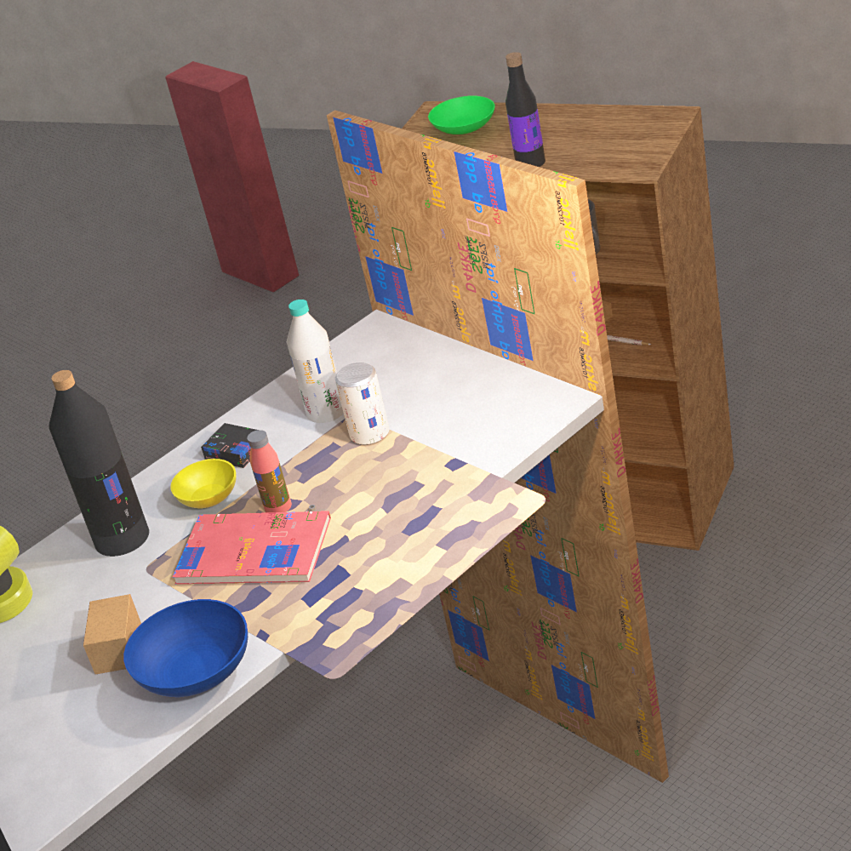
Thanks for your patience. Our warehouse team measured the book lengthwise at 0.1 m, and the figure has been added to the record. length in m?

0.1 m

